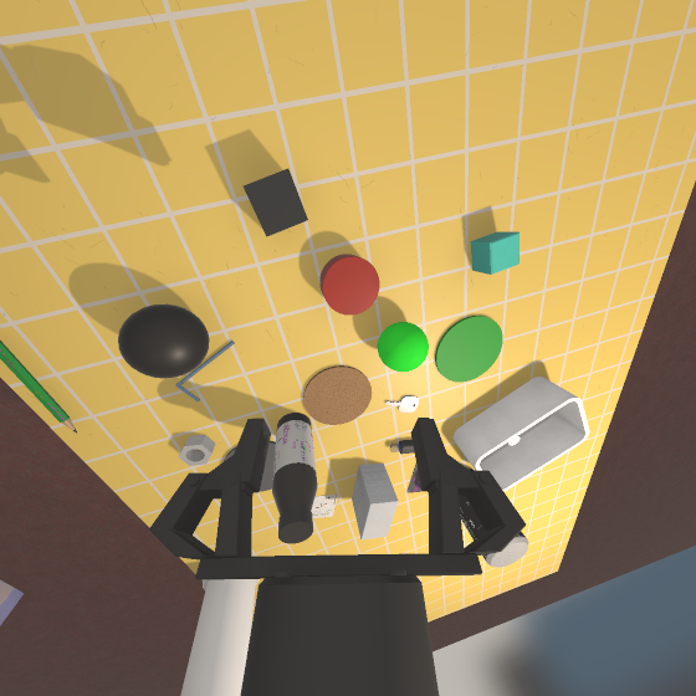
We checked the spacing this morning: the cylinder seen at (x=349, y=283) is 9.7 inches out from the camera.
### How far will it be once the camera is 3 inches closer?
6.7 inches

